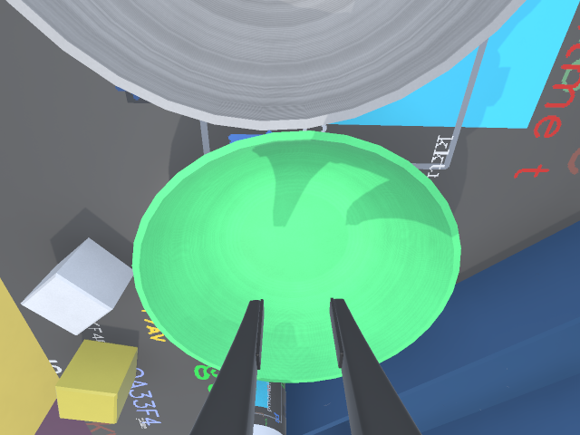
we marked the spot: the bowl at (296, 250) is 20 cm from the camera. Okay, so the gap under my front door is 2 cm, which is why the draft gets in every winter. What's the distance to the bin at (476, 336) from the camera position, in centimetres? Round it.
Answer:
19
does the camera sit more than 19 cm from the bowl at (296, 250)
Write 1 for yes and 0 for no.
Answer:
1
